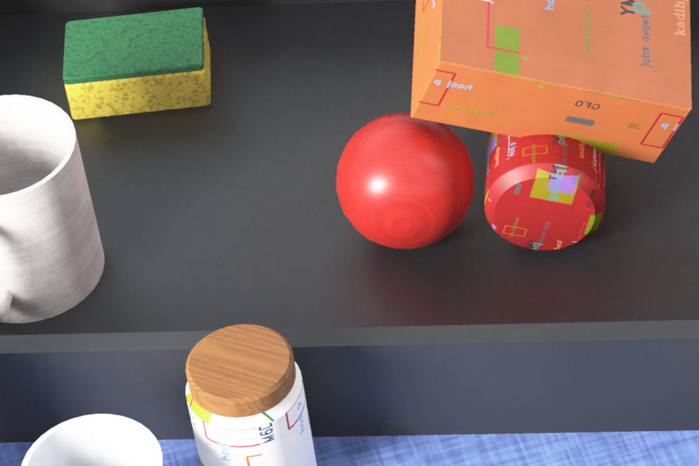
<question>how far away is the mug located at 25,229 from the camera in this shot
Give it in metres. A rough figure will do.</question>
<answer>Approx. 1.6 m</answer>
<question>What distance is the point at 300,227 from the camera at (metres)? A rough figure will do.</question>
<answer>Approx. 1.6 m</answer>
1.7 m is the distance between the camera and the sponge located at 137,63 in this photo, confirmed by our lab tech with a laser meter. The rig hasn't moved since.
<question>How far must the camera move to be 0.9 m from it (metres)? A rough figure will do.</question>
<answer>0.8 m</answer>
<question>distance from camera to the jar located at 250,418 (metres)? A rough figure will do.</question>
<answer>Approx. 1.4 m</answer>
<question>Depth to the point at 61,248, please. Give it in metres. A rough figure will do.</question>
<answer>Approx. 1.6 m</answer>
